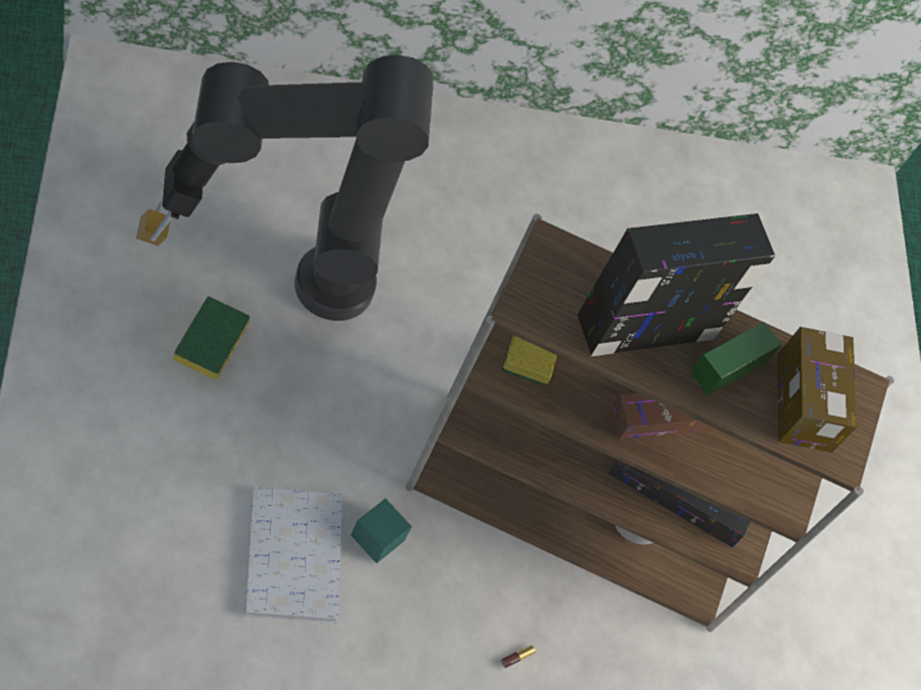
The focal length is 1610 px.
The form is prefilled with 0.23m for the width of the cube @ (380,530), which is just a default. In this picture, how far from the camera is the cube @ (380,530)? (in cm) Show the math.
Physical span: about 7.4 cm
Endpoints: (361, 547), (399, 513)
Apparent span = sqrt((399 - 361)^2 + (547 - 513)^2) = 51 px
Depth = focal length * physical span / apparent span = 1610 * 7.4 / 51 = 233.6 cm
